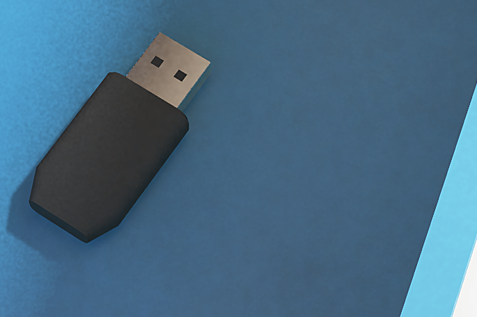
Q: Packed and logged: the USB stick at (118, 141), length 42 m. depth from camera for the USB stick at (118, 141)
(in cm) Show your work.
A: 42 m can't be right, so I'll go by the picture.
Real span ≈ 4.2 cm
Edge pixels: (56, 225), (187, 47)
Apparent span = sqrt((187 - 56)^2 + (225 - 47)^2) = 221 px
Focal length ≈ 1890 px
Distance from the camera = focal length * real span / apparent span = 1890 * 4.2 / 221 = 35.9 cm
